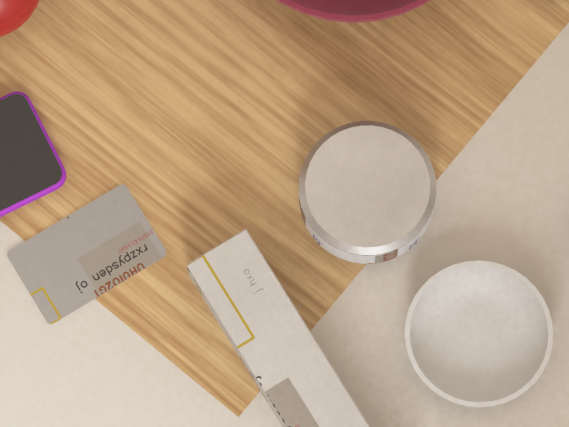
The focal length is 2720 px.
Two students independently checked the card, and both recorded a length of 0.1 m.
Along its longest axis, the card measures 0.1 m.
